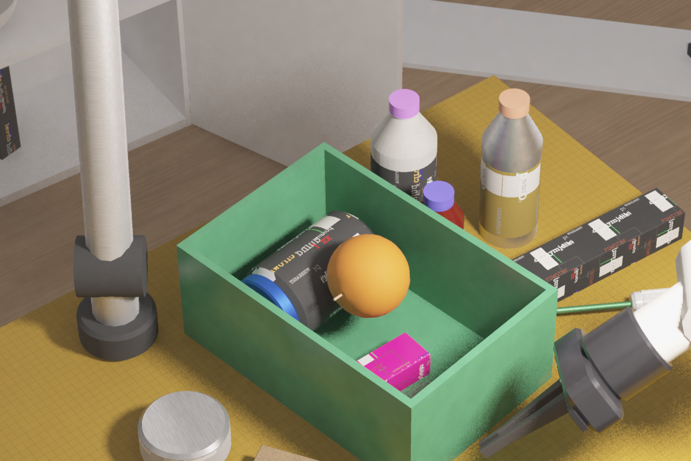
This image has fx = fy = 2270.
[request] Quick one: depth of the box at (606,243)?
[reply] The depth is 2.25 m.
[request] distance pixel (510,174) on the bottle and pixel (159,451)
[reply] Looks like 0.45 m.
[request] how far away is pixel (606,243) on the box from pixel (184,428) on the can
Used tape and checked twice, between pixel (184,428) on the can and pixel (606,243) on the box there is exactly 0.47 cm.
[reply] I think there's been a mix-up: it looks like 0.47 m, not 0.47 cm.
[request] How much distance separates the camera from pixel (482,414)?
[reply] Pixel (482,414) sits about 2.1 m away.
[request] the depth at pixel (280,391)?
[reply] I'd estimate 2.14 m.
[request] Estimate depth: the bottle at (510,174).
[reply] That's 2.23 m.
